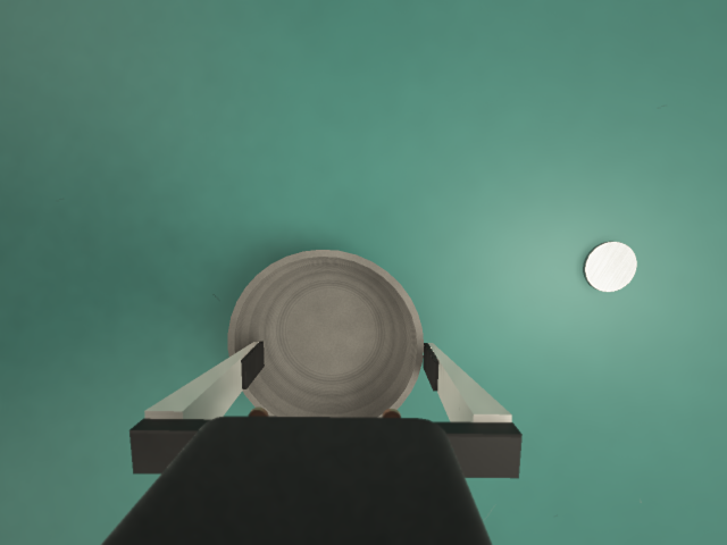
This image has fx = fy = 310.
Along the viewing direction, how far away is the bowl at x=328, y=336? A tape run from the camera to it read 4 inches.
4 inches
